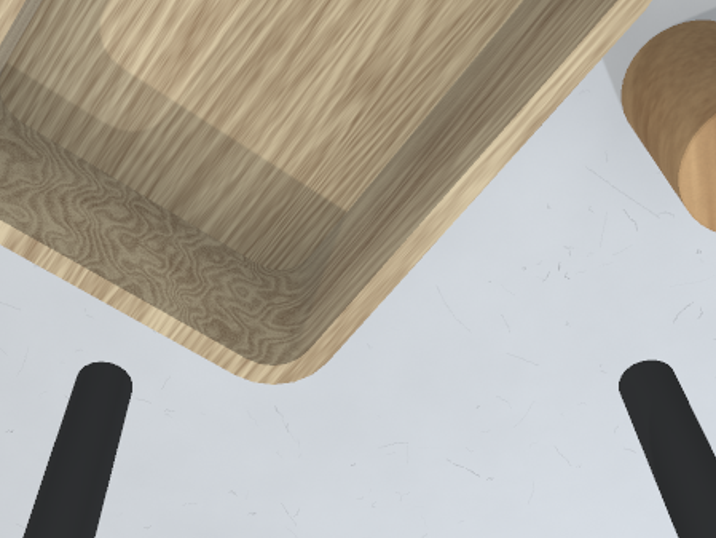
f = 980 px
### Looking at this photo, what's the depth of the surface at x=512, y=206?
35.2 cm

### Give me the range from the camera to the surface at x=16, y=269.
35.9 cm

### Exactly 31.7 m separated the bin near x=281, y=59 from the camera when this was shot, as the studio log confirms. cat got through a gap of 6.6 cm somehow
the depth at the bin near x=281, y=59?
About 31.7 cm, going by the photo. Is 31.7 m a typo?

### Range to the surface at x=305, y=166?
33.7 cm

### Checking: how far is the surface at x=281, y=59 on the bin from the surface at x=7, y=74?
9 cm

